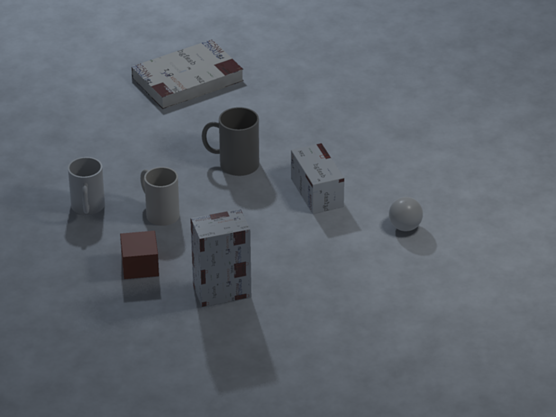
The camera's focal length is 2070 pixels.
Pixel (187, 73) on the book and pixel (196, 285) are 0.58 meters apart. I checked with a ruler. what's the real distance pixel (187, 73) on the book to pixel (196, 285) 0.58 meters.
